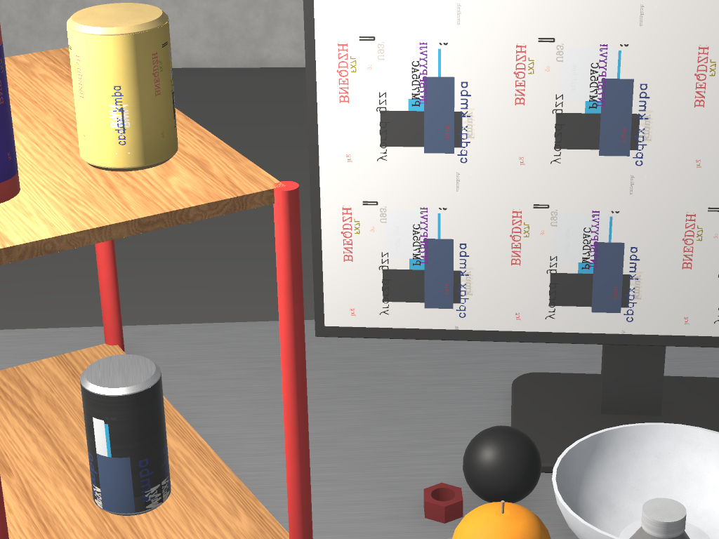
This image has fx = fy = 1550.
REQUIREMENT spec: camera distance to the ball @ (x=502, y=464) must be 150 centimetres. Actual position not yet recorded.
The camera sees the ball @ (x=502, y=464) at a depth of 128 centimetres.
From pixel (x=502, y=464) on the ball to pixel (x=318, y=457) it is 19 centimetres.
